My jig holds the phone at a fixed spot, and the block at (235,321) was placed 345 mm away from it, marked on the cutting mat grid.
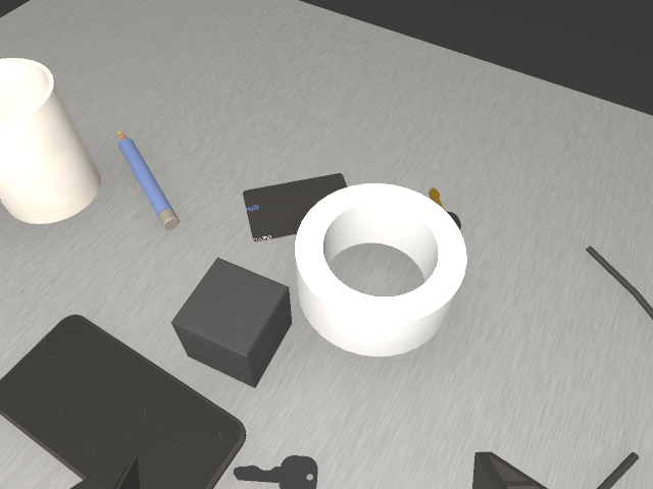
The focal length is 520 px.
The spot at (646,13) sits 2592 mm from the camera.
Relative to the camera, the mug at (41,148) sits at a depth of 406 mm.
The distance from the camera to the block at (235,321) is 345 mm.
